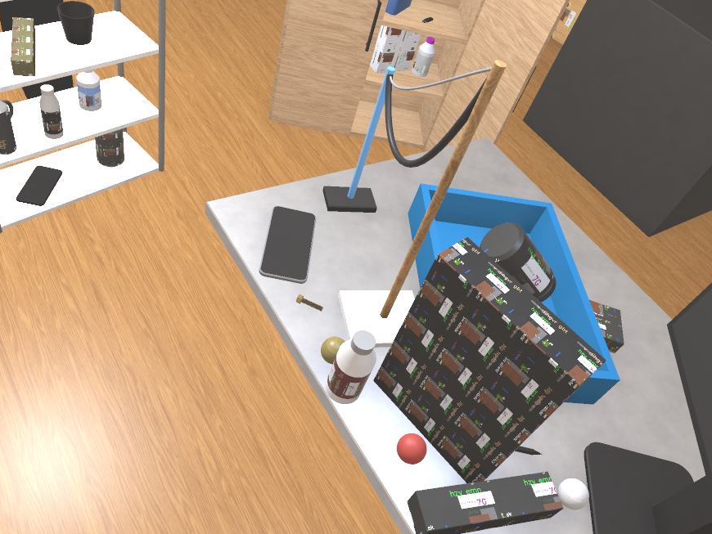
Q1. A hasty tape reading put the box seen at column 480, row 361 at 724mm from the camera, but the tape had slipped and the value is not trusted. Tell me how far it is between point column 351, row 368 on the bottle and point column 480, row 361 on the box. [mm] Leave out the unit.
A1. 173

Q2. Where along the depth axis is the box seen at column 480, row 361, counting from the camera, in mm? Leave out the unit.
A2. 695

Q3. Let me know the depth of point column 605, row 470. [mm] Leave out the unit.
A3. 863

